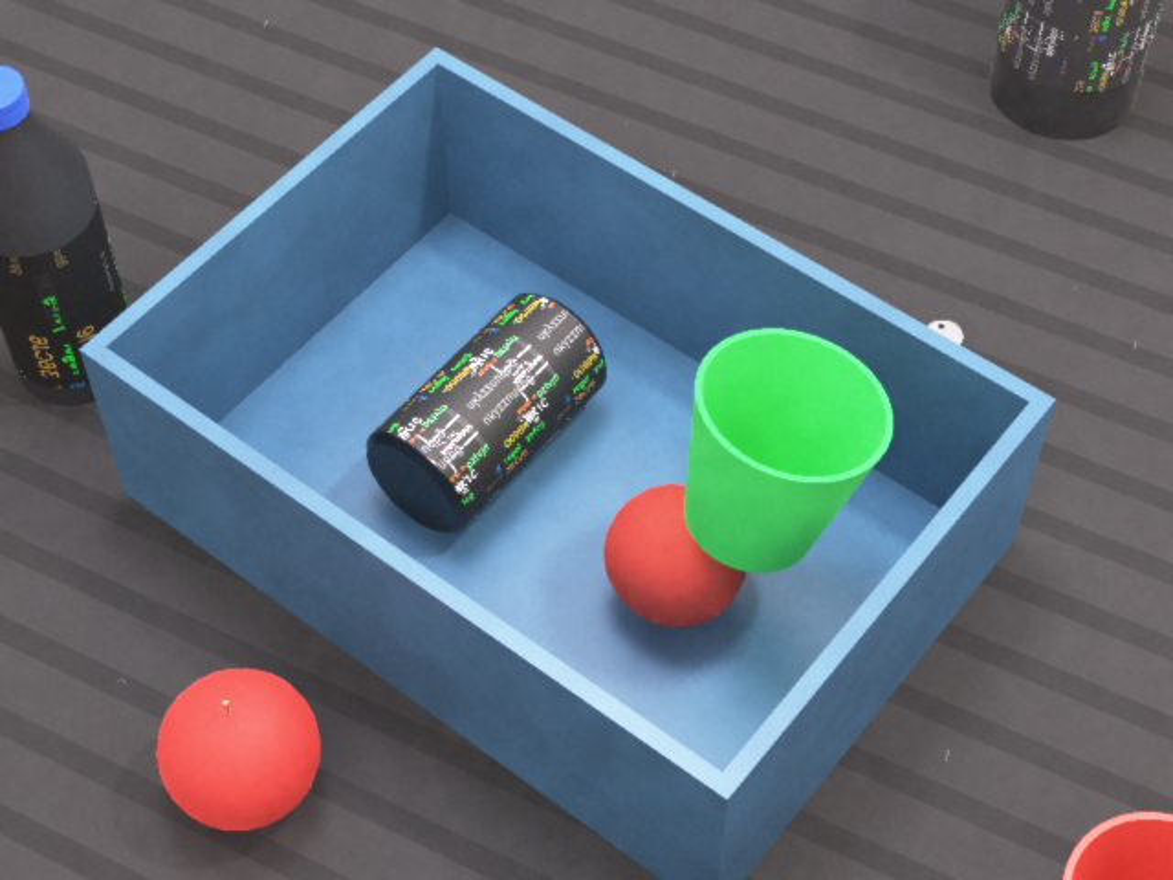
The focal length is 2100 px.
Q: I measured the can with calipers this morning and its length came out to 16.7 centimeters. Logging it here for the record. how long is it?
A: You said it's 16.7 centimeters.
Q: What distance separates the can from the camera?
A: The depth is 130.2 centimeters.
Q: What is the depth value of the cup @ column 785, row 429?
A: The camera is 125.1 centimeters from the cup @ column 785, row 429.
